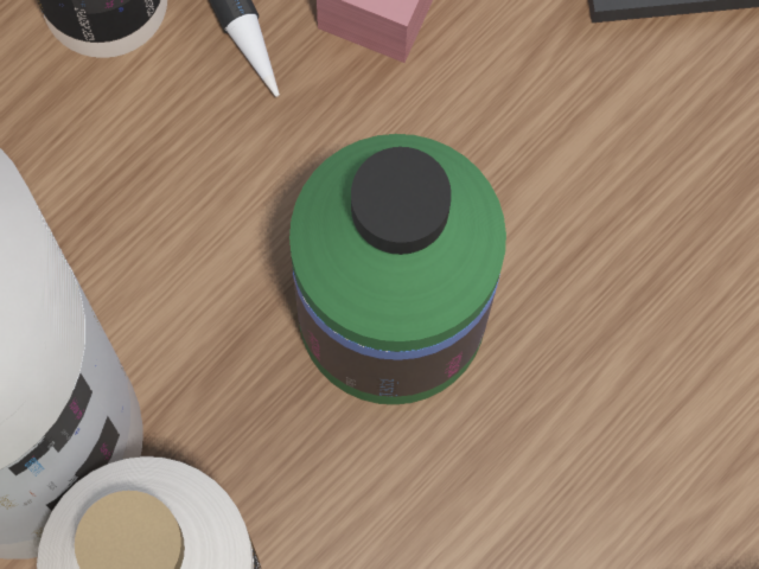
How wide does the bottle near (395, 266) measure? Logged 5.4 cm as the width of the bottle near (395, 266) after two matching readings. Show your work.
Actual span = 5.4 cm (from the question)
Answer: 5.4 cm
